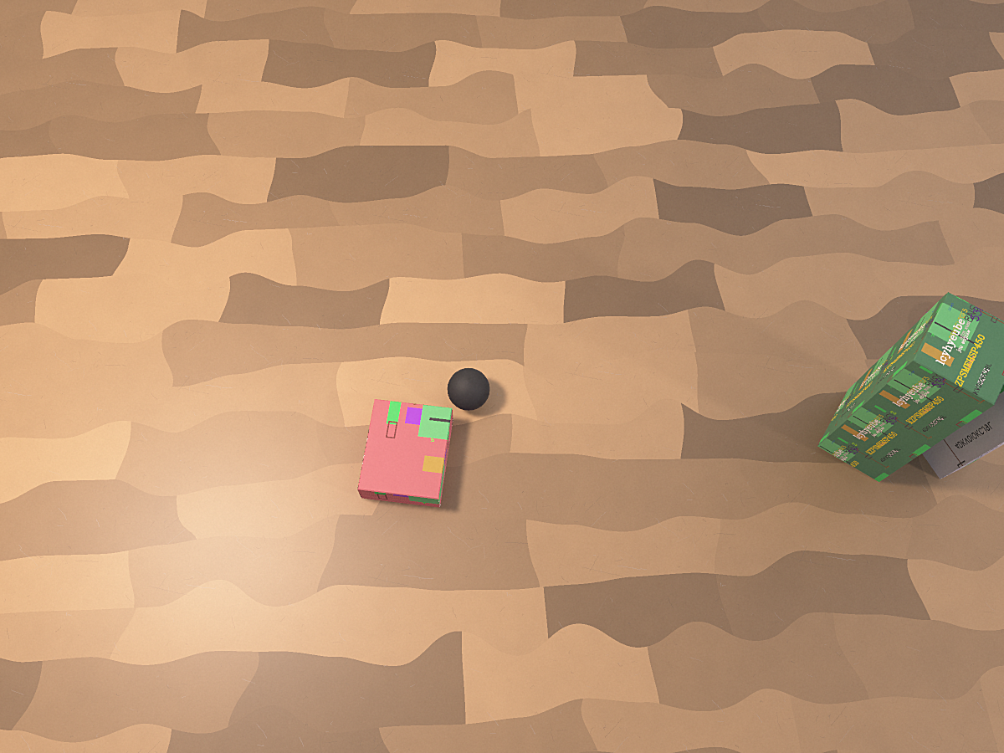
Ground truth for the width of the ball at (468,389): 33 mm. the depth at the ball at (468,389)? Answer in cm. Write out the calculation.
Actual size = 3.3 cm (as stated)
Edges: (448, 389), (489, 389)
Apparent size = 489 − 448 = 41 px
Focal length ≈ 850 px
Depth = focal length × actual size / apparent size = 850 × 3.3 / 41 = 68.4 cm
